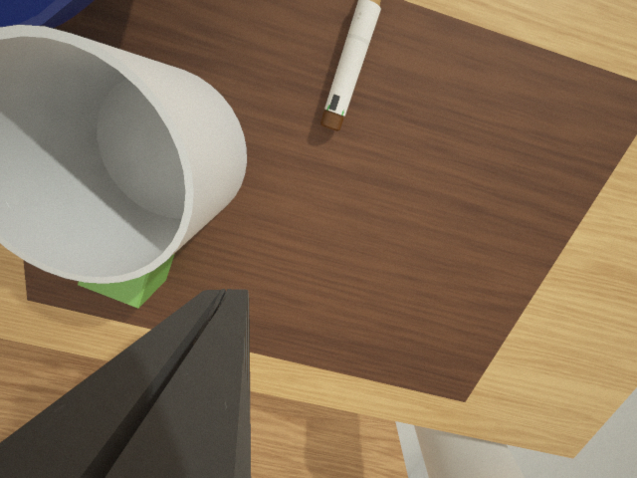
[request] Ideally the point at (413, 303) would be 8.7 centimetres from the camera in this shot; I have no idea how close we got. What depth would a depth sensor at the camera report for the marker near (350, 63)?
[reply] The depth is 15.7 centimetres.
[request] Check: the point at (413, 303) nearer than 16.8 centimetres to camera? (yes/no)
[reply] no
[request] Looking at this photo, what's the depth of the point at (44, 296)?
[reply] I'd say 22.9 centimetres.
